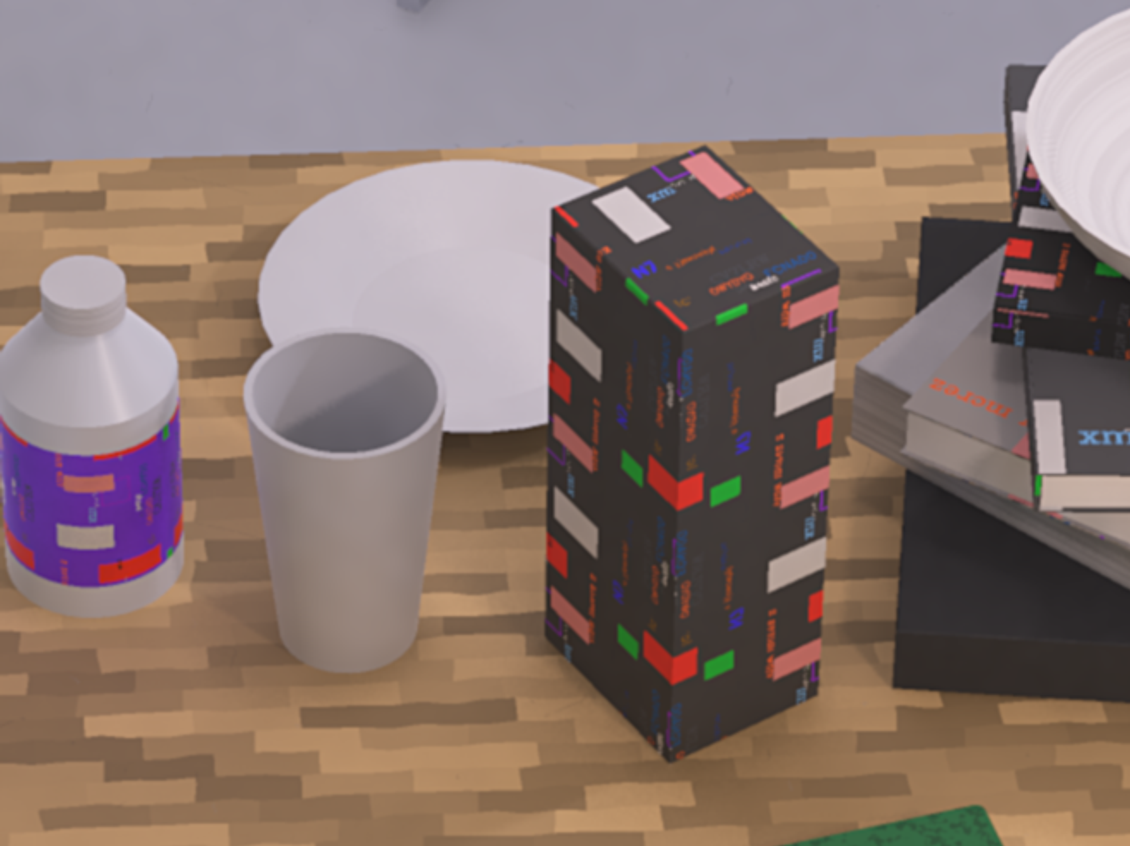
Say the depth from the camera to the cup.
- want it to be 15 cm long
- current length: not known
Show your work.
Actual span ≈ 12.6 cm
Opposite edges: (345, 328), (345, 671)
Apparent span = 671 - 328 = 343 px
Focal length ≈ 6600 px
Depth = focal length · actual span / apparent span = 6600 · 12.6 / 343 = 242.4 cm
